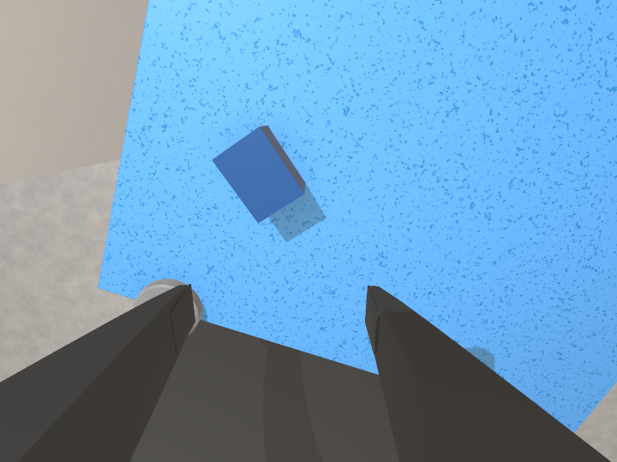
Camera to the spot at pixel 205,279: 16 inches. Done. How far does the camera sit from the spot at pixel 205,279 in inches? 16 inches
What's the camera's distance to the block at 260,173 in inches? around 12.1 inches
